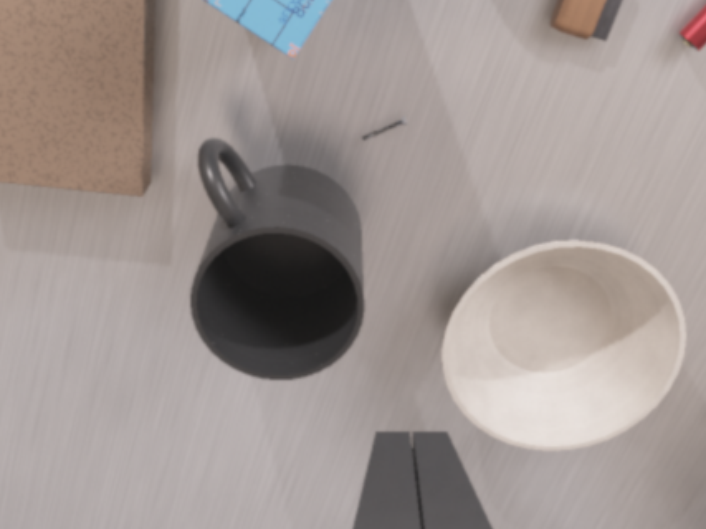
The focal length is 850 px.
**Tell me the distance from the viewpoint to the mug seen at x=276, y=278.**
approx. 49.2 cm

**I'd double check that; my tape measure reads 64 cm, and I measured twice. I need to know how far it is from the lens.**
64 cm

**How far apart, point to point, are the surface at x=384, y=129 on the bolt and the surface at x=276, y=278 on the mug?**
approx. 14 cm

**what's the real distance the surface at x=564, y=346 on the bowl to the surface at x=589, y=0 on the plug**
approx. 26.5 cm

